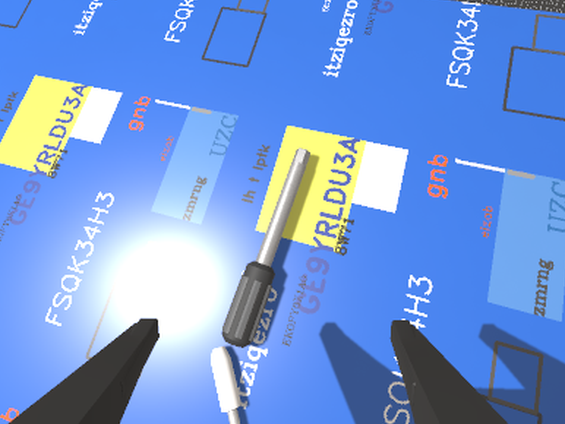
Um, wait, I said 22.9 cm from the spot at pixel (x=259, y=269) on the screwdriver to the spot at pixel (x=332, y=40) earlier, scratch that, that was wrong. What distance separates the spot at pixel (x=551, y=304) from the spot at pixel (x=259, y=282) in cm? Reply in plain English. Roughly 16.2 cm in a straight line.
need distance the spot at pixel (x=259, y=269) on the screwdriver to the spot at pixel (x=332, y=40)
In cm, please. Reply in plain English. About 17.4 cm, straight-line.
